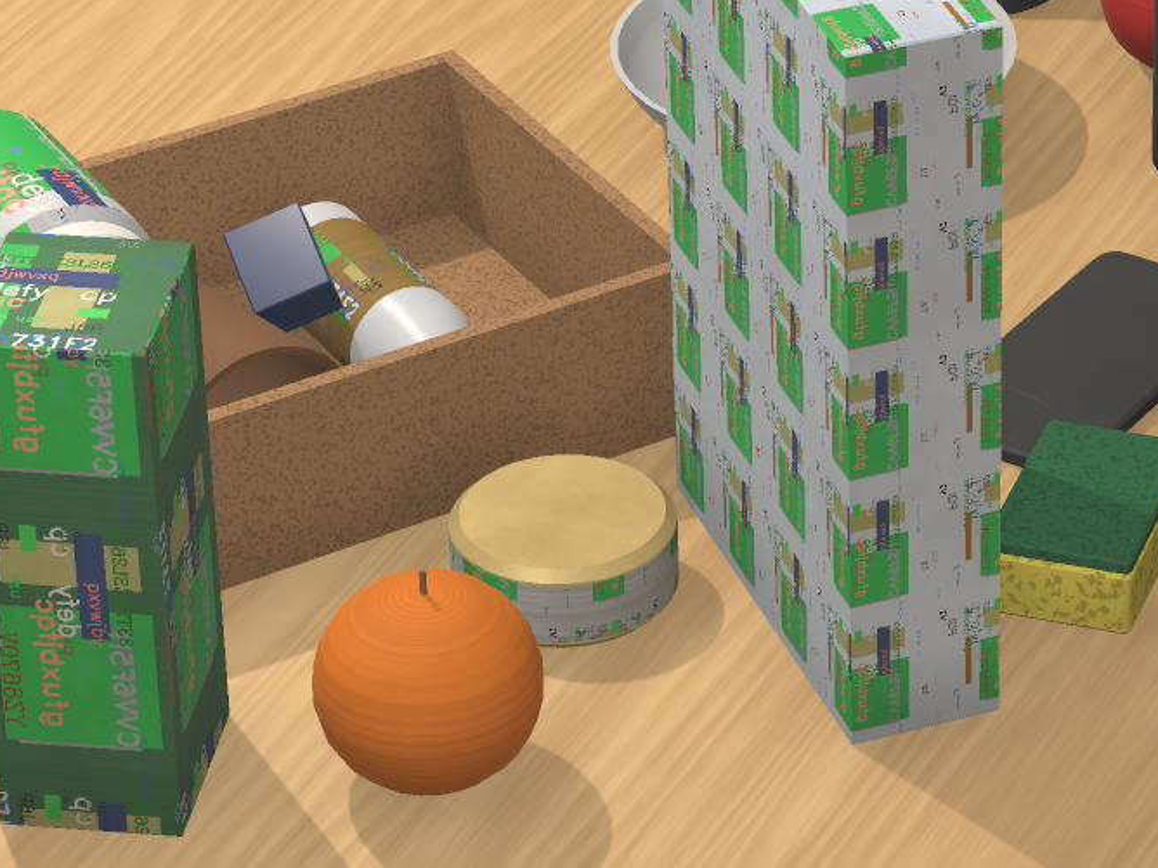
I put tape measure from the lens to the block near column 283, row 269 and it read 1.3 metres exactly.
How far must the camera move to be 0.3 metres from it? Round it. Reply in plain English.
Going by the figure you gave, it's 1 metre.
